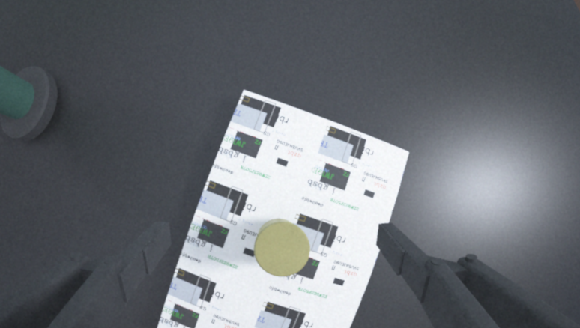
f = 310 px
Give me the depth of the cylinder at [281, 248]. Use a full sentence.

Relative to the camera, the cylinder at [281, 248] sits at a depth of 19.8 centimetres.

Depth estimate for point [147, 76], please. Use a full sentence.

Seen from the camera, point [147, 76] lies at a depth of 29.1 centimetres.

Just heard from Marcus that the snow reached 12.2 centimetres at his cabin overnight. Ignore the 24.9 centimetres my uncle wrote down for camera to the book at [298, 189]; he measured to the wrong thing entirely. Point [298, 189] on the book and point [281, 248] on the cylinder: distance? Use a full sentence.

The straight-line distance between point [298, 189] on the book and point [281, 248] on the cylinder is 7.7 centimetres.

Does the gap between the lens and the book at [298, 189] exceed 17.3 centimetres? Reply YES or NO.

YES

